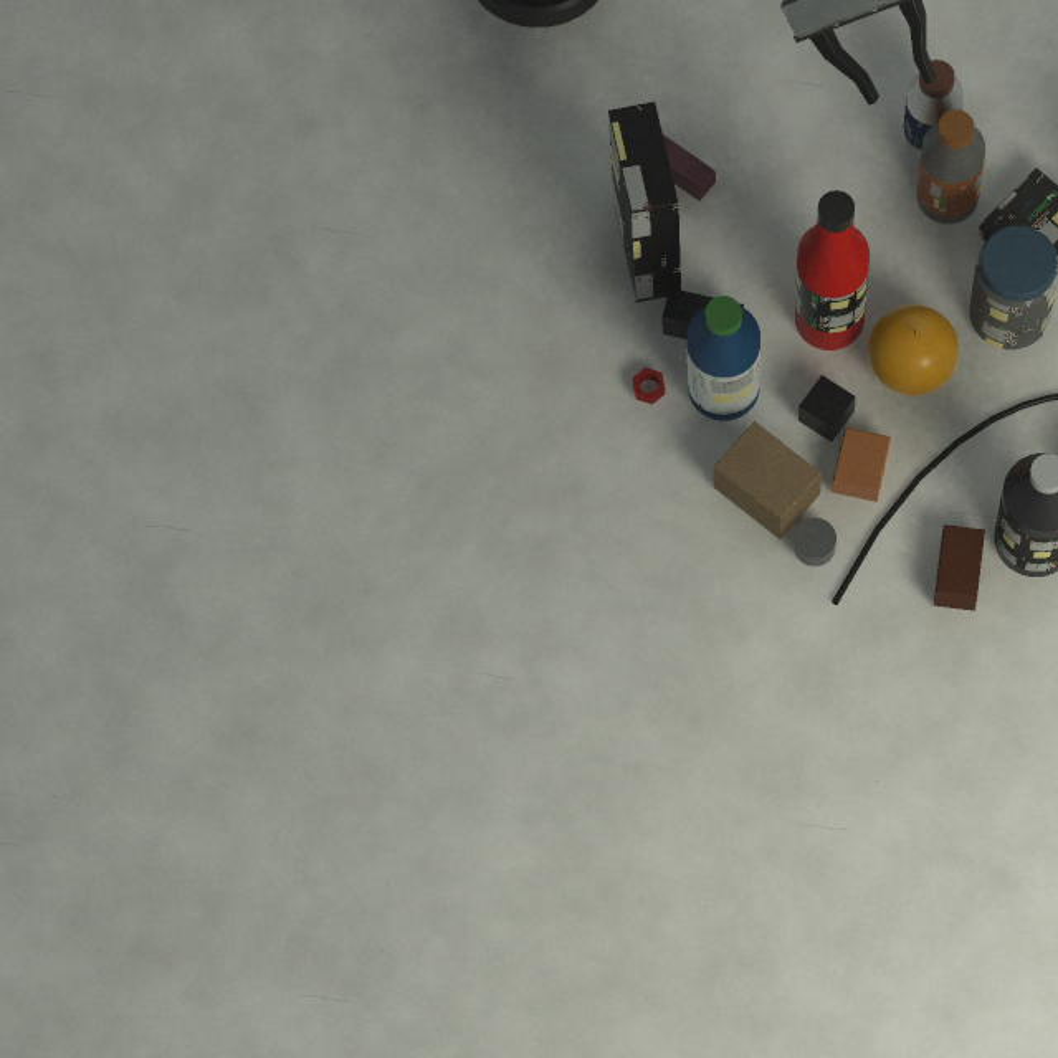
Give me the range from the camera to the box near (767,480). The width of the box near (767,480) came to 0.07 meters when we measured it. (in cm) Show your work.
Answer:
True span ≈ 7.0 cm (your figure)
Opposite edges: (729, 450), (805, 510)
Span in the image = √((805 − 729)² + (510 − 450)²) = 97 px
Focal length ≈ 4010 px
Depth = focal length × true span / span in the image = 4010 × 7.0 / 97 = 289.4 cm
